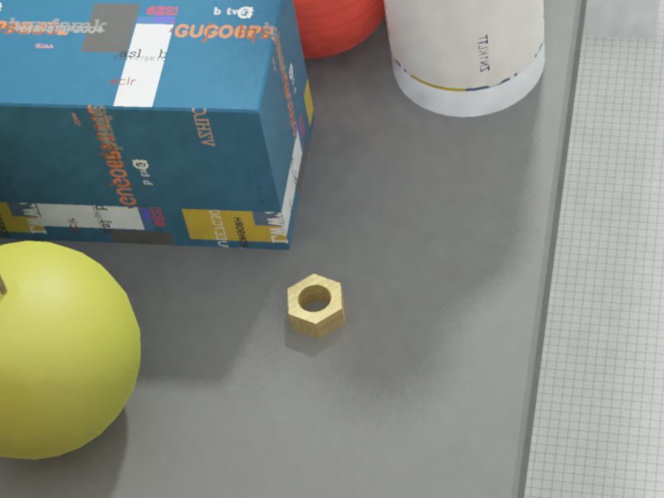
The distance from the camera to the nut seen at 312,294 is 628 millimeters.
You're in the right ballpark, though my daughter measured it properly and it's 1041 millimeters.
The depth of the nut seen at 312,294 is 1041 millimeters.
